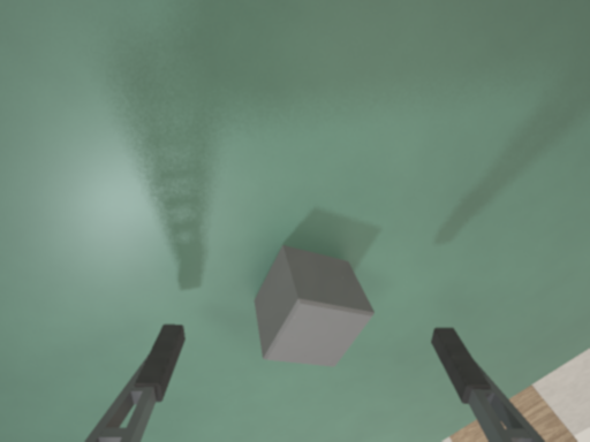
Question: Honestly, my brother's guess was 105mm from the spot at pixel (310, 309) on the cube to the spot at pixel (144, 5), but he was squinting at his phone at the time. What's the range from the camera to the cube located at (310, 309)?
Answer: Approx. 129mm.

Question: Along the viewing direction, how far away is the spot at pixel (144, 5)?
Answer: Approx. 98mm.

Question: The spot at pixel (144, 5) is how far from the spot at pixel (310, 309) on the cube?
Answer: Approx. 110mm.

